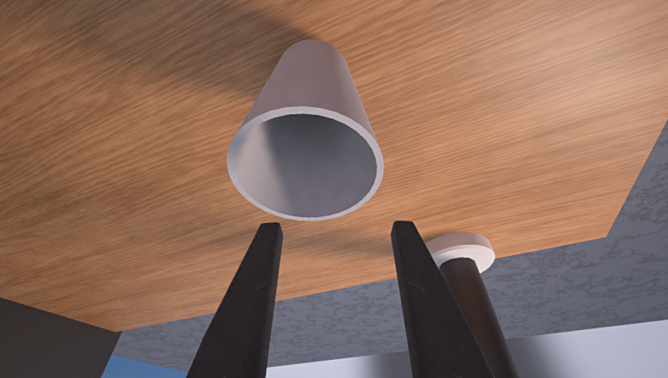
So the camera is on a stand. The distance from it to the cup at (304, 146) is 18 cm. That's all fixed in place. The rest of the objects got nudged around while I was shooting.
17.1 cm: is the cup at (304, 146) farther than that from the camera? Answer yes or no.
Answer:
yes
